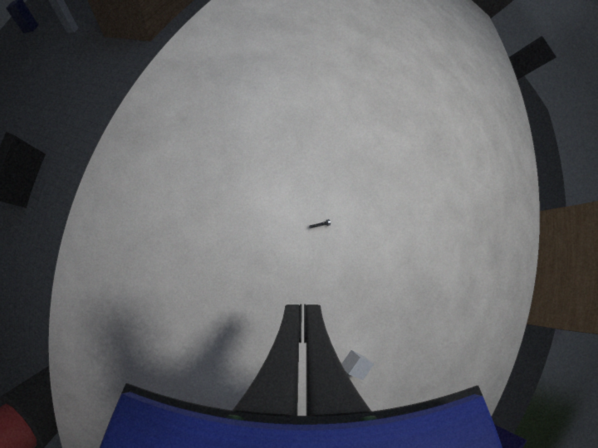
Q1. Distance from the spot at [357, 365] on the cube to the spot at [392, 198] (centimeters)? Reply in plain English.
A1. 16 centimetres

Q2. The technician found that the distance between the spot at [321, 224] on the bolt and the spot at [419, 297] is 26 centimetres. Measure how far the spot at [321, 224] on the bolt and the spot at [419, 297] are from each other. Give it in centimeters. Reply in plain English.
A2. Straight line: 26 centimetres.

